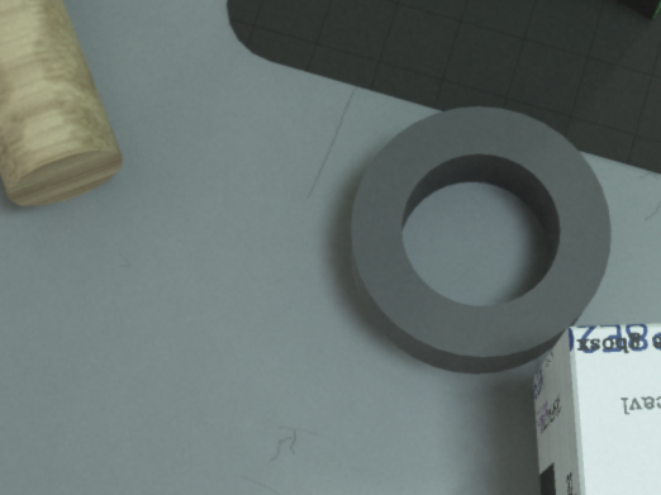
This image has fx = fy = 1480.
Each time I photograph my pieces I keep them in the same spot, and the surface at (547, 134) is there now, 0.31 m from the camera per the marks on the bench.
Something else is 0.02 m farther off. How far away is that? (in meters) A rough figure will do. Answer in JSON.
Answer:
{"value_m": 0.33}
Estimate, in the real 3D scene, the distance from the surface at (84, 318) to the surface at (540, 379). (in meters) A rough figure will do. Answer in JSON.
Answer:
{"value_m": 0.1}
